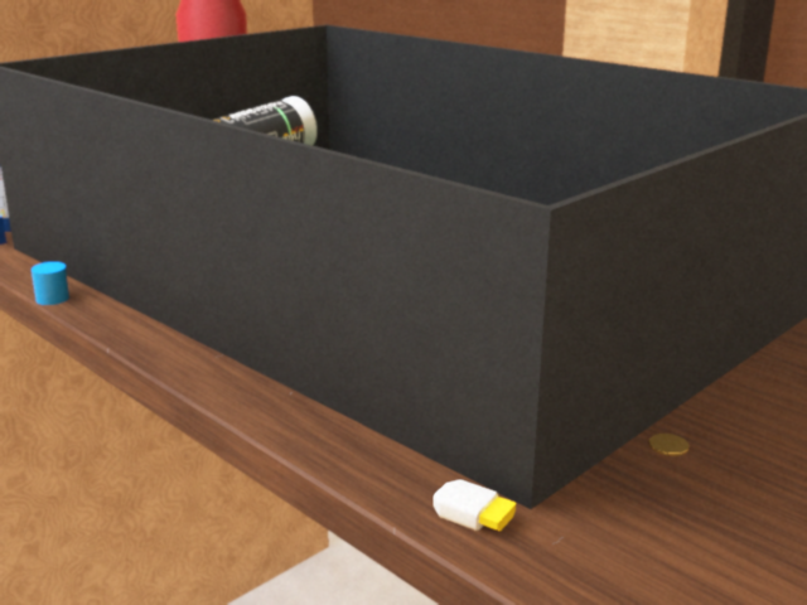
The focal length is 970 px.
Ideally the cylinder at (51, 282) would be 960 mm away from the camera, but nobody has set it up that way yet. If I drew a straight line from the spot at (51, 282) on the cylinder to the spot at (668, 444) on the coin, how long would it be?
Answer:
493 mm.
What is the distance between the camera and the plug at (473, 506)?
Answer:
508 mm.
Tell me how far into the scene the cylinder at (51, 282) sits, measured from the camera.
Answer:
778 mm.
